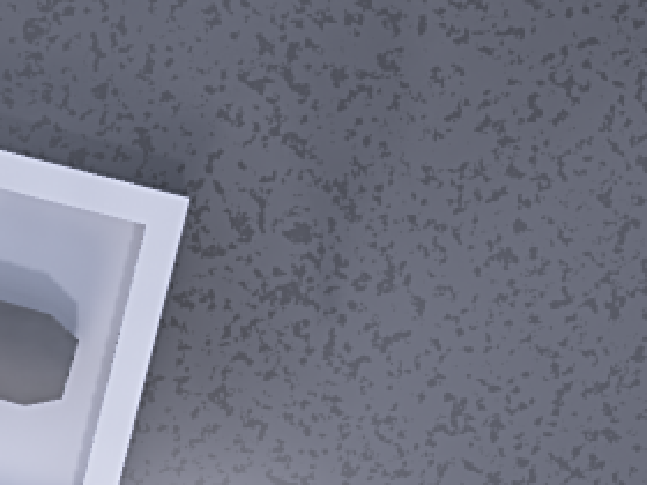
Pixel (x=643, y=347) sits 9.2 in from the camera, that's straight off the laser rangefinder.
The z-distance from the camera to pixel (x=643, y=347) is 9.2 in.
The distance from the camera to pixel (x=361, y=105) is 8.5 in.
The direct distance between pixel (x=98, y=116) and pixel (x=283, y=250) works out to 2.1 in.
